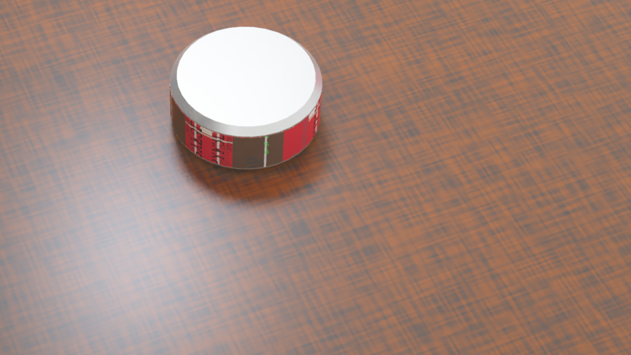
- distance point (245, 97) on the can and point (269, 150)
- approx. 3.2 centimetres
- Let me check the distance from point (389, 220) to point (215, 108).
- approx. 11.3 centimetres
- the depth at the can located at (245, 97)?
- approx. 94.7 centimetres
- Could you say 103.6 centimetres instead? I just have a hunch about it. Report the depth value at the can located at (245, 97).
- approx. 94.7 centimetres
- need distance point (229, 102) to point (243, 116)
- approx. 1.3 centimetres
